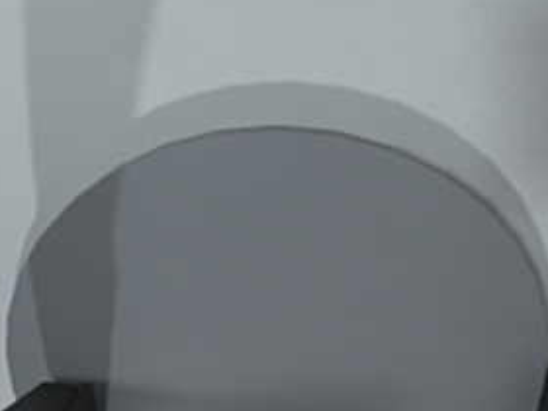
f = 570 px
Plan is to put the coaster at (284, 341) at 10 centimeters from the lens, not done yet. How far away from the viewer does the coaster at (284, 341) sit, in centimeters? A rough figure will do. 9 centimeters.
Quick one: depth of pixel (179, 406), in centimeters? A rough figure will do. 9 centimeters.
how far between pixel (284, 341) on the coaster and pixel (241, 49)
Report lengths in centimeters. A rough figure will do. 4 centimeters.
